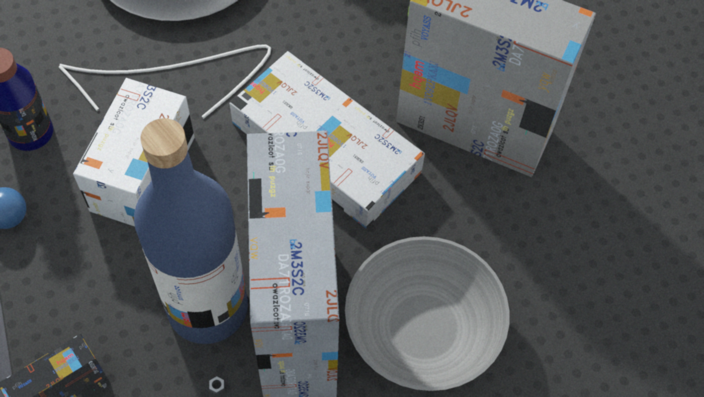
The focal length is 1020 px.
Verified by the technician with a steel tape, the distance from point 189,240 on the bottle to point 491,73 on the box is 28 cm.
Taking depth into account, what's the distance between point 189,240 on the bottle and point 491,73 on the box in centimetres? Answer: The answer is 28 cm.
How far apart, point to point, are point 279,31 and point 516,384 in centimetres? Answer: Straight line: 39.2 cm.
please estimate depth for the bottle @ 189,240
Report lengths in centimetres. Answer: Depth: 66.1 cm.
